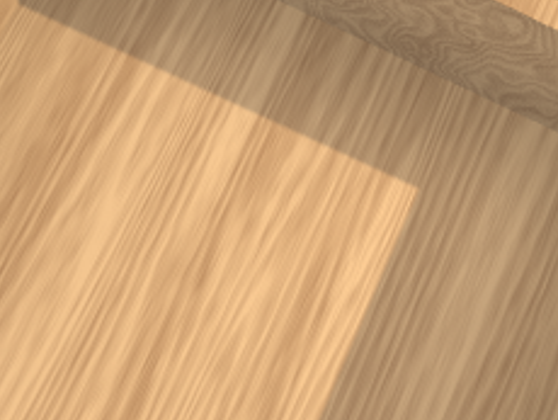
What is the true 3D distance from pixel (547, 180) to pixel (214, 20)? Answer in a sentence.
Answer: The segment joining pixel (547, 180) and pixel (214, 20) has a length of 0.104 m.
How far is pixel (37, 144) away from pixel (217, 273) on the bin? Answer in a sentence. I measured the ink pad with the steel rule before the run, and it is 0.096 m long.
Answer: Going straight from pixel (217, 273) on the bin to pixel (37, 144) covers 0.057 m.
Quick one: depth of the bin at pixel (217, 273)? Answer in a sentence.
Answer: The scene depth at the bin at pixel (217, 273) is 0.183 m.
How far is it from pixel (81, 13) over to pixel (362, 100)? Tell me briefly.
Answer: The Euclidean distance from pixel (81, 13) to pixel (362, 100) measures 0.079 m.
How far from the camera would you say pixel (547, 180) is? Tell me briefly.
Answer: The z-distance from the camera to pixel (547, 180) is 0.186 m.
